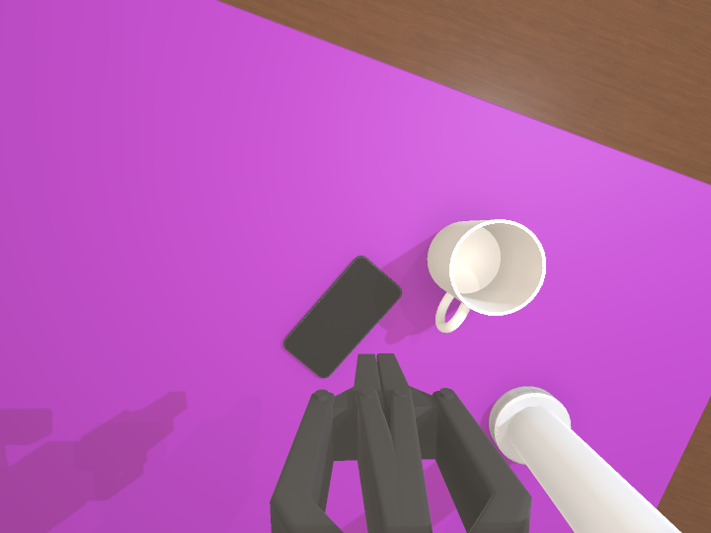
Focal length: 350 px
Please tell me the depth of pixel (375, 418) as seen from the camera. 10 centimetres
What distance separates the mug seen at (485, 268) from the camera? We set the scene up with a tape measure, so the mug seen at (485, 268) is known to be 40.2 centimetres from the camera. 40.2 centimetres
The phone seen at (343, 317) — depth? 40.3 centimetres
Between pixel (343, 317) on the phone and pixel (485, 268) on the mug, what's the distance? 17.2 centimetres
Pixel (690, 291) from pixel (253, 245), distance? 51.2 centimetres
